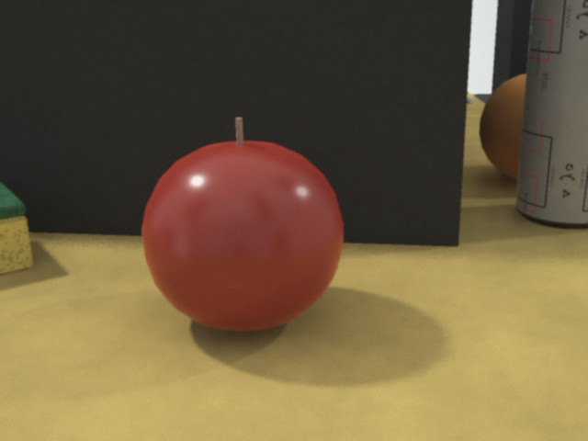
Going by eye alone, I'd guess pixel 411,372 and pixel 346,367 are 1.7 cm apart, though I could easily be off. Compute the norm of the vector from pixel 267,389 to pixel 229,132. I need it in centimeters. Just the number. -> 16.1
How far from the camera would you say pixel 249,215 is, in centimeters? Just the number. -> 24.9
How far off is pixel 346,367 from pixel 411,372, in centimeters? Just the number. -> 2.3
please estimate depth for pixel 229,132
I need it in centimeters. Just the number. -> 36.9
